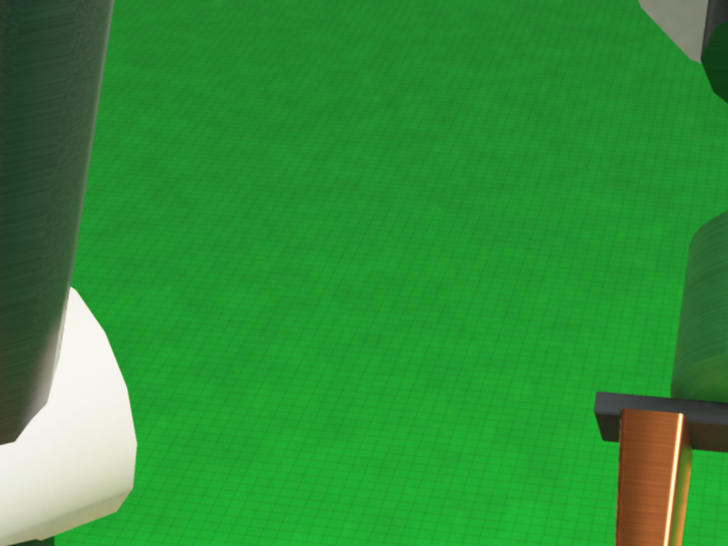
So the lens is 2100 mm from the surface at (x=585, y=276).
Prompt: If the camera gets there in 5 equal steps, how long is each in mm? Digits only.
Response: 420

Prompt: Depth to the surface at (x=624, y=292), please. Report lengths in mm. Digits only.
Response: 2067

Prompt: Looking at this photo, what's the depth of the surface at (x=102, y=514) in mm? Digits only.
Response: 624

